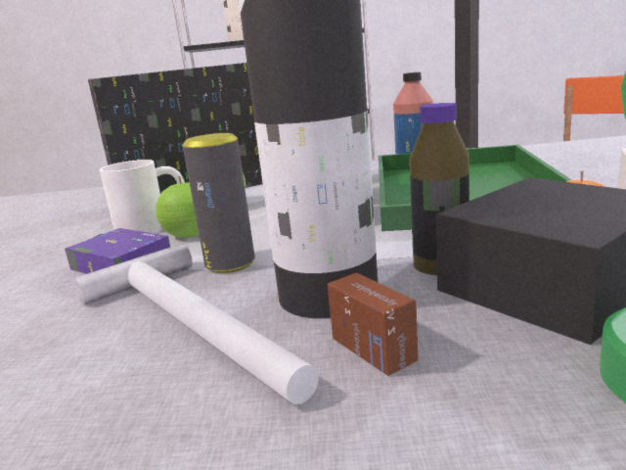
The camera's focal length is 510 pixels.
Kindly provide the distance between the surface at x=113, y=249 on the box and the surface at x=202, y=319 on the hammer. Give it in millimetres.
about 213 mm
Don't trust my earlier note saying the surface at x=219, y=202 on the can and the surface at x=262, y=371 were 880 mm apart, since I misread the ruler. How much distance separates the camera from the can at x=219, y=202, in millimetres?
about 489 mm
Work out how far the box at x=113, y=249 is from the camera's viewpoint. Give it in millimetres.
about 542 mm
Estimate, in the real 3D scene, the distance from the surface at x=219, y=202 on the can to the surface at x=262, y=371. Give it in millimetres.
about 215 mm
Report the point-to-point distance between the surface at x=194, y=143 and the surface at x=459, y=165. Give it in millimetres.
about 240 mm
